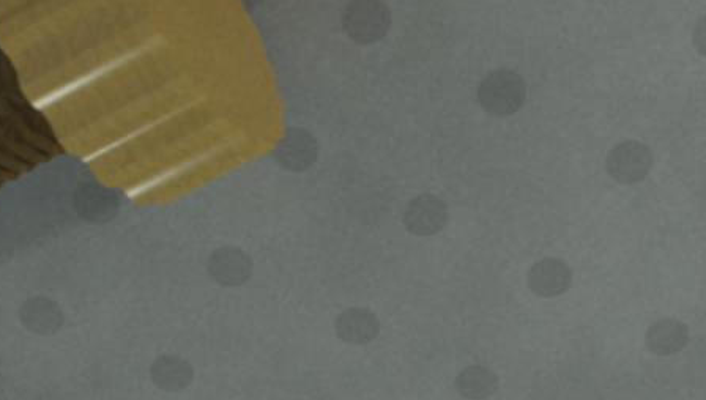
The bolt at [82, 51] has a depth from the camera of 124 millimetres.
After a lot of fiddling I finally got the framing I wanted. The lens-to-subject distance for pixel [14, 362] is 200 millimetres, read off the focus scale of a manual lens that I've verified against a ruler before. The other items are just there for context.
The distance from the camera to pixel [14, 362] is 200 millimetres.
